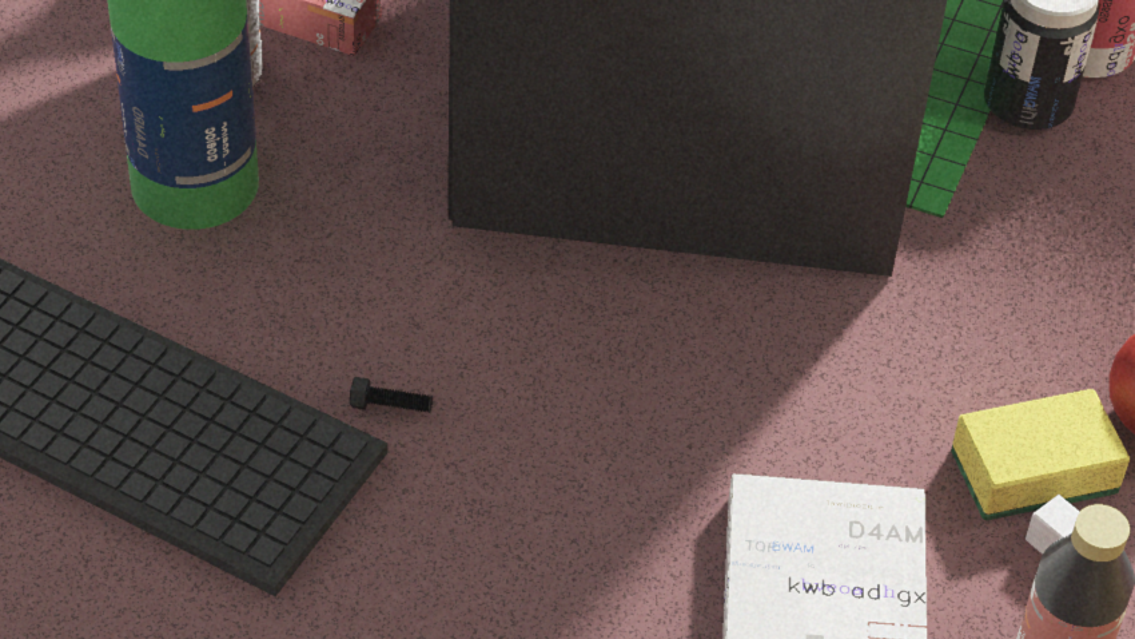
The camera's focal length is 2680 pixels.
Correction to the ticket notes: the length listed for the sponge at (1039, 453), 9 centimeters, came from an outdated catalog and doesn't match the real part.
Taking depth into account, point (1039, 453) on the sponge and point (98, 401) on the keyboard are 59 centimeters apart.
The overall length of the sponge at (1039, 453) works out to 10 centimeters.
